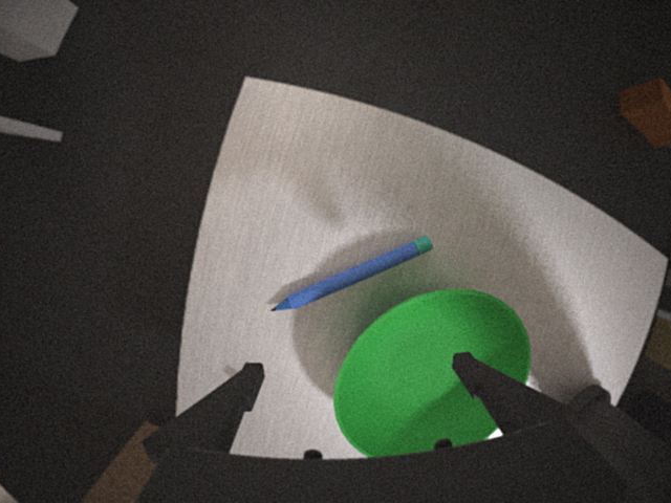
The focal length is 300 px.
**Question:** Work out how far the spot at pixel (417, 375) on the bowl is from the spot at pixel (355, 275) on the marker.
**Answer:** 0.103 m

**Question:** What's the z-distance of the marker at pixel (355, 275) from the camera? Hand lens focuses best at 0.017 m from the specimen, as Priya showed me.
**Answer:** 0.209 m

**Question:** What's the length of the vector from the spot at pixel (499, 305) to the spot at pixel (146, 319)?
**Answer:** 1.256 m

